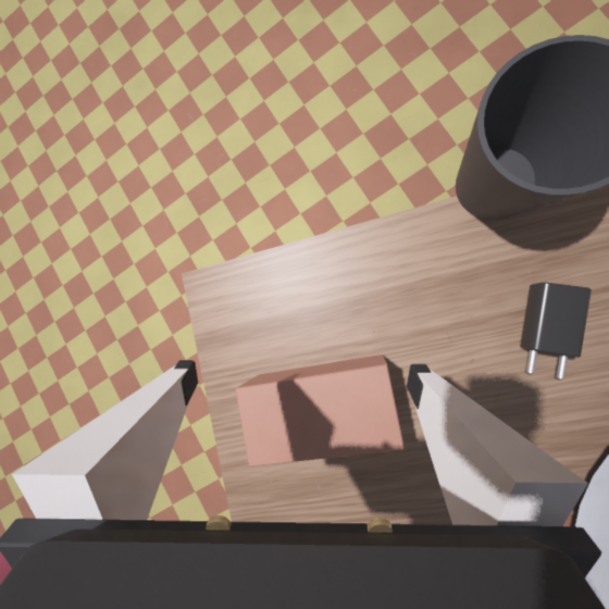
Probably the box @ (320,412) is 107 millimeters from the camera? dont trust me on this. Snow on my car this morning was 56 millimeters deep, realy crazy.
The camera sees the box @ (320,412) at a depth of 202 millimeters.
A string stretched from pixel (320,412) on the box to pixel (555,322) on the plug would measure 170 millimeters.
